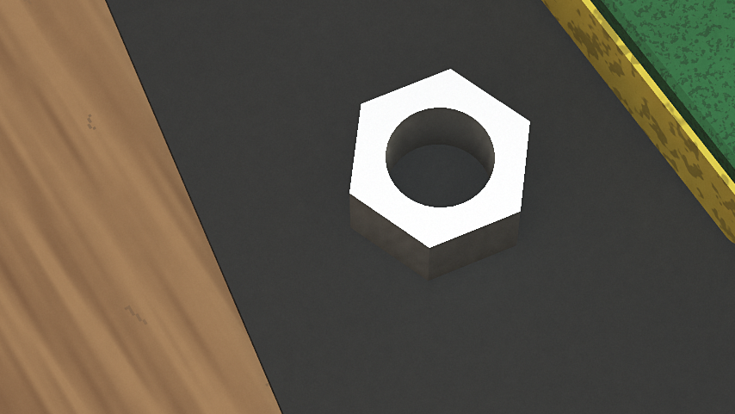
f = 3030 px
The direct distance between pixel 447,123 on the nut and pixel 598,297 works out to 3.5 centimeters.
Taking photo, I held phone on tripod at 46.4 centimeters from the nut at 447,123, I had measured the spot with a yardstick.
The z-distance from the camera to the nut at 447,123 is 46.4 centimeters.
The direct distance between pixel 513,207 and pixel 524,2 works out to 4.4 centimeters.
